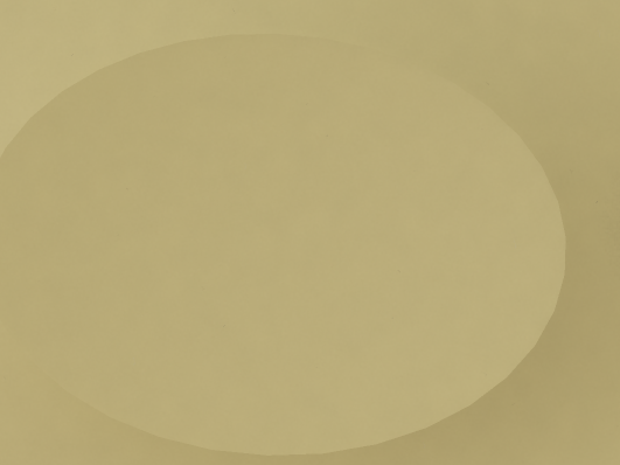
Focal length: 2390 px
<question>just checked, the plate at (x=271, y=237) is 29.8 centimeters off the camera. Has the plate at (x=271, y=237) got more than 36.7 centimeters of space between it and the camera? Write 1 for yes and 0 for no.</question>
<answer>0</answer>
